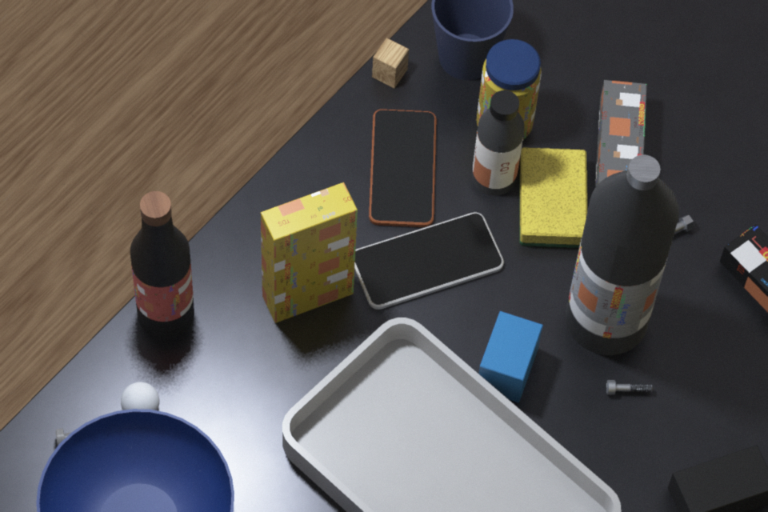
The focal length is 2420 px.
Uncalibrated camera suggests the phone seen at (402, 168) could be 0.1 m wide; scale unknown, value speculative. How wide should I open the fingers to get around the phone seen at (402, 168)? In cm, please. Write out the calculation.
Depth: about 263.7 cm
Edge pixels: (371, 166), (435, 169)
Size in pixels = sqrt((435 - 371)^2 + (169 - 166)^2) = 64 px
Real size = depth * size in pixels / focal length = 263.7 * 64 / 2420 = 7.0 cm
